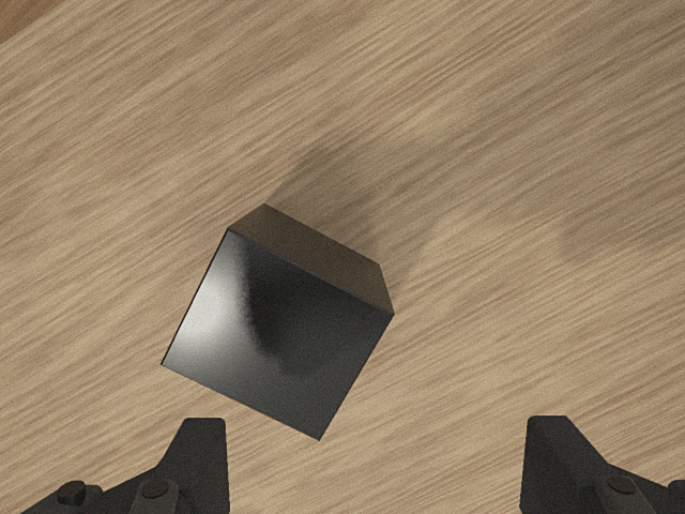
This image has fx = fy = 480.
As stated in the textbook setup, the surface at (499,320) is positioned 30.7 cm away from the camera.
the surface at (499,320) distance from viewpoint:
30.7 cm
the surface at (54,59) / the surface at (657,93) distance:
34.8 cm
